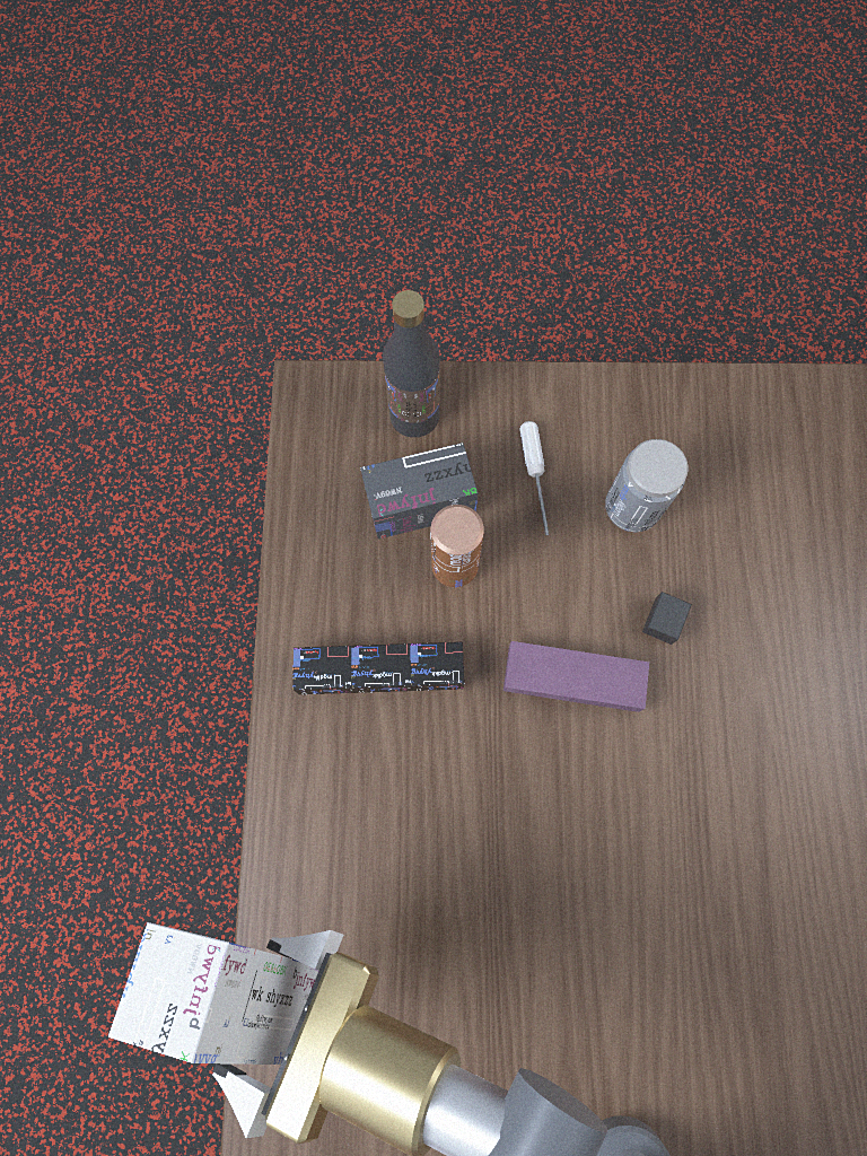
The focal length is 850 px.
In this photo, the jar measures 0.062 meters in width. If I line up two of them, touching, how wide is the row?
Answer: 0.124 meters
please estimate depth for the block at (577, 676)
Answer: Roughly 0.917 meters
